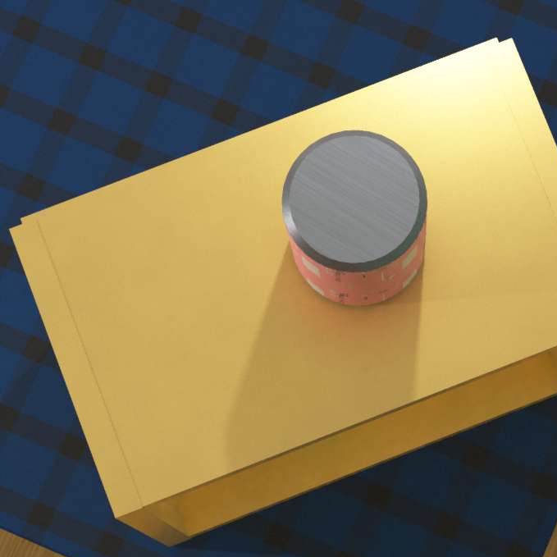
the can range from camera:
1103 mm
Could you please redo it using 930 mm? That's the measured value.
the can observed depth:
930 mm
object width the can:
61 mm
